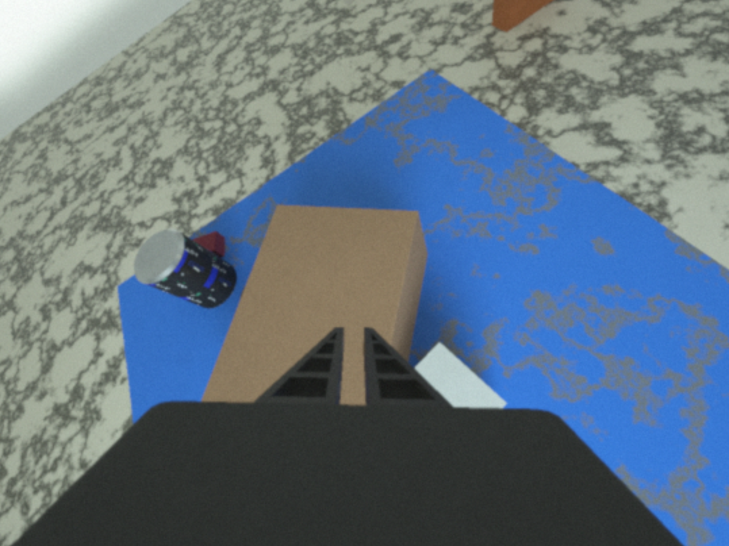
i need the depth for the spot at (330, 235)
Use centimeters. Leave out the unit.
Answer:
32
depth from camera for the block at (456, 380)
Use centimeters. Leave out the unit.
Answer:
25.8
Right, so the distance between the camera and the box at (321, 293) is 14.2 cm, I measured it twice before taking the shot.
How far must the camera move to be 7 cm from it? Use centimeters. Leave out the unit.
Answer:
7.2
